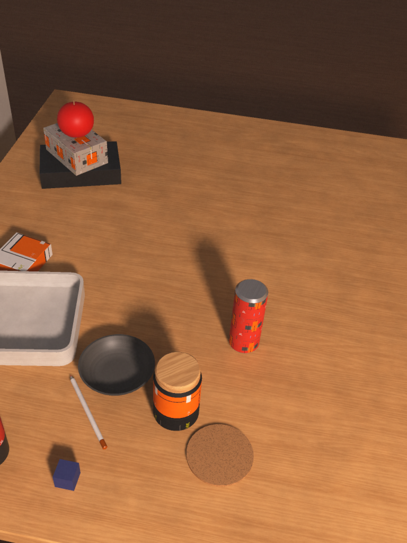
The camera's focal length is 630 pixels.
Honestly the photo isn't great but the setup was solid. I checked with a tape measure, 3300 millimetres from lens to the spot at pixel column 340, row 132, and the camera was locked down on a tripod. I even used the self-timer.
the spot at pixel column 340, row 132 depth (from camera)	3300 millimetres.
